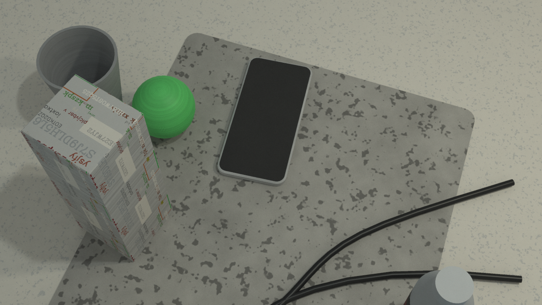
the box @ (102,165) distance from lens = 524 mm.
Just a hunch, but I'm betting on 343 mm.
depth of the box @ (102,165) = 524 mm.
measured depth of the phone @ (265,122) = 752 mm.
